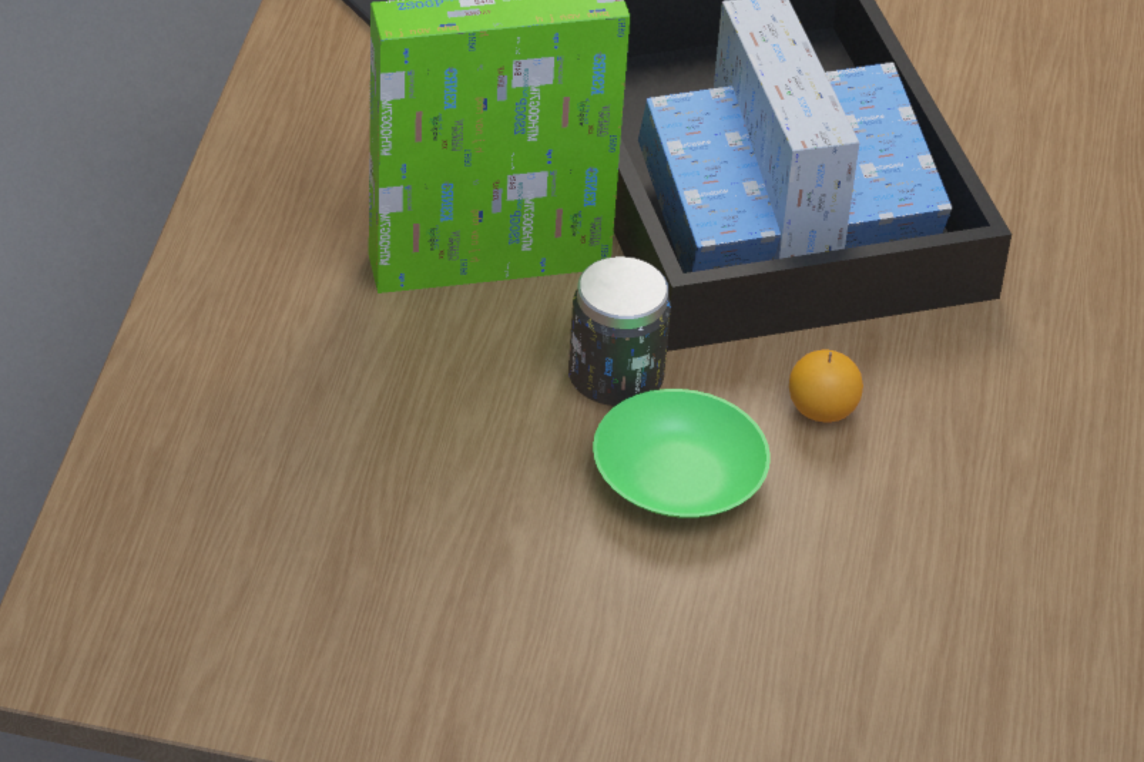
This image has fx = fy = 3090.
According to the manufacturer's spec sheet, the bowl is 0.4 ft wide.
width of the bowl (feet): 0.4
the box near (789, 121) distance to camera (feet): 7.4
